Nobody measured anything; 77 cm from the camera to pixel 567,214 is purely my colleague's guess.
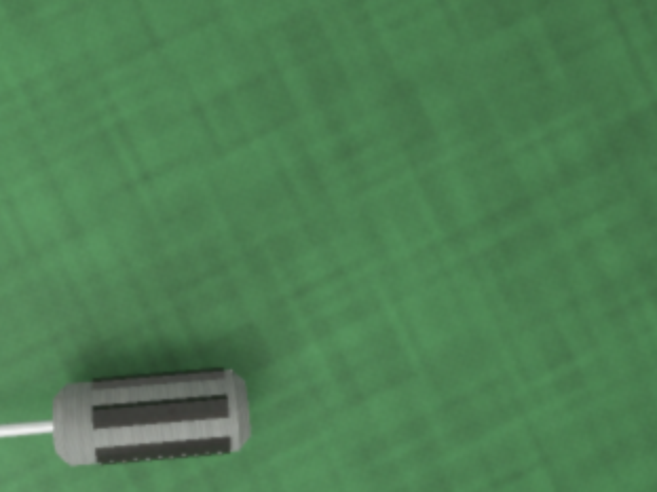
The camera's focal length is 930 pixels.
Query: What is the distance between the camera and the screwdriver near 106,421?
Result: 21.8 cm
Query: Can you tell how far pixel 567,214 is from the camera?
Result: 25.5 cm
